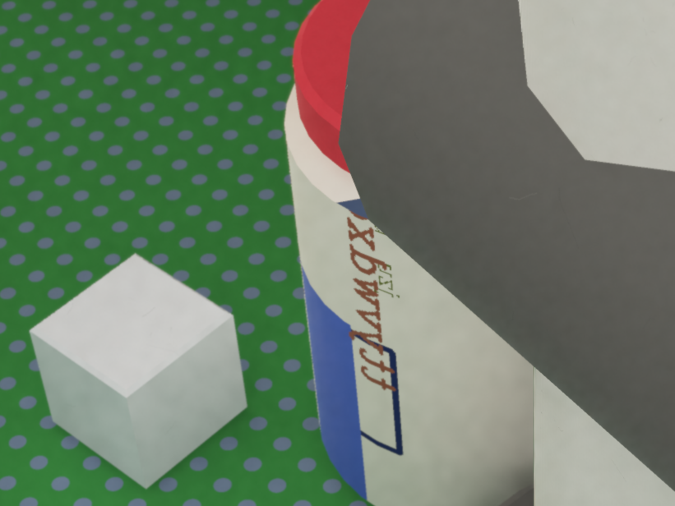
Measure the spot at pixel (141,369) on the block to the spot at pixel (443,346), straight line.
0.09 m

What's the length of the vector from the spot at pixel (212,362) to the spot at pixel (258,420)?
0.03 m

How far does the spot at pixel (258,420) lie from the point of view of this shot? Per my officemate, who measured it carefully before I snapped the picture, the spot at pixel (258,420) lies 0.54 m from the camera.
0.54 m

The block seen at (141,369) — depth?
0.5 m

